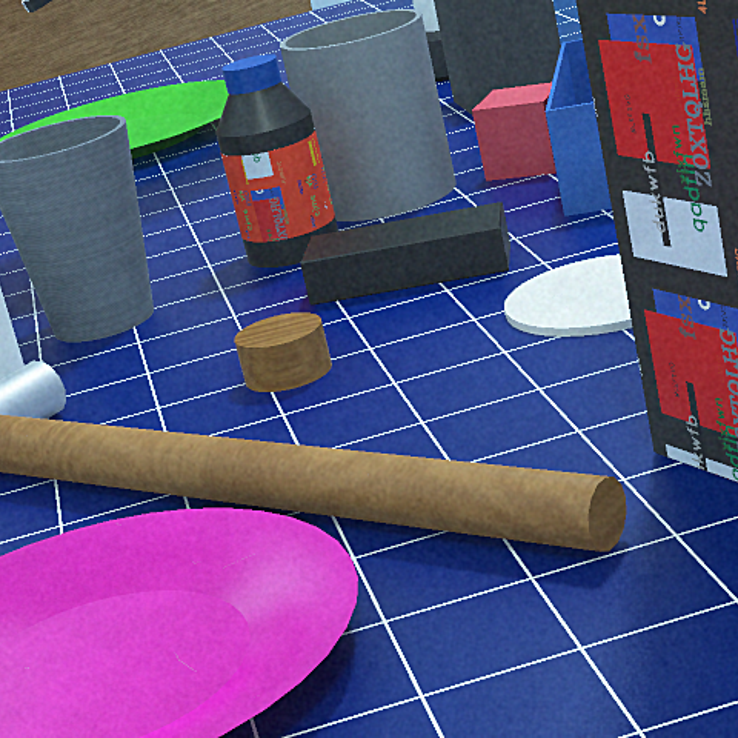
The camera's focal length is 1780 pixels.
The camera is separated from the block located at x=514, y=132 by 101 cm.
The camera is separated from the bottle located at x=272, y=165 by 94 cm.
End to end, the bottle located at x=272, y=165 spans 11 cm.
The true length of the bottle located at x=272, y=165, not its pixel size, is 11 cm.
